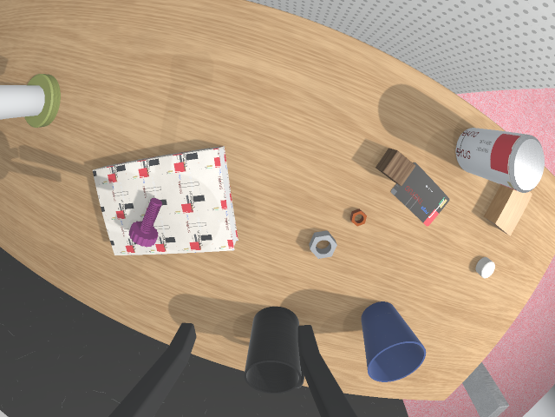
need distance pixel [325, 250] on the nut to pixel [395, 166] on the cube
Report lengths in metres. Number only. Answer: 0.147
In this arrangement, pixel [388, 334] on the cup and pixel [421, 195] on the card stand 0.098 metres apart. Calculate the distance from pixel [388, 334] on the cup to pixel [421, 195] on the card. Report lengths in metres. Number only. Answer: 0.098
